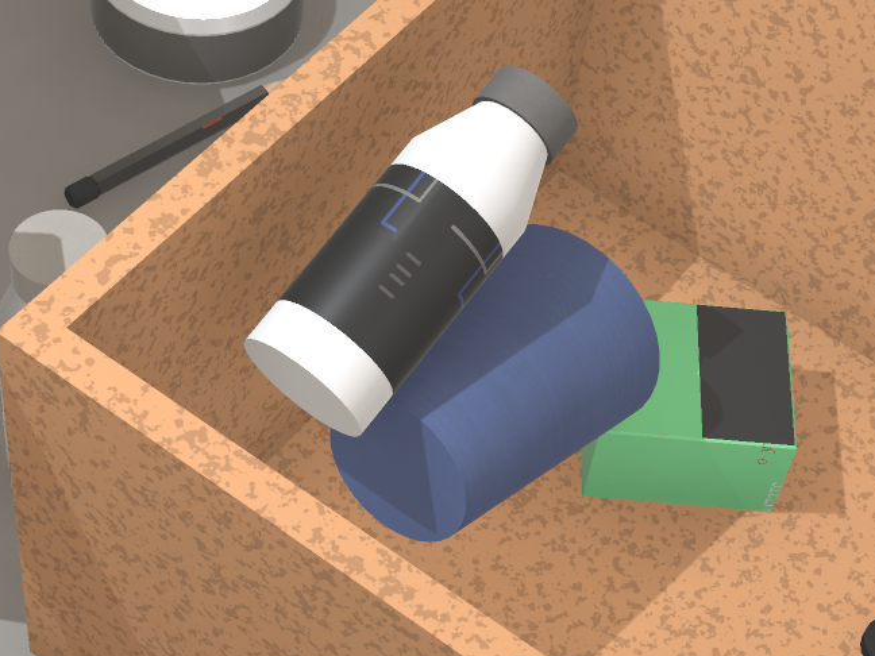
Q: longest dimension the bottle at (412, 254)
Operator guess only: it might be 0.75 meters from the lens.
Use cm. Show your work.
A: Distance ≈ 65.5 cm
Endpoints: (292, 400), (549, 85)
Size in the image = √((549 - 292)² + (400 - 85)²) = 407 px
Focal length ≈ 2220 px
True size = distance · size in the image / focal length = 65.5 · 407 / 2220 = 12.0 cm
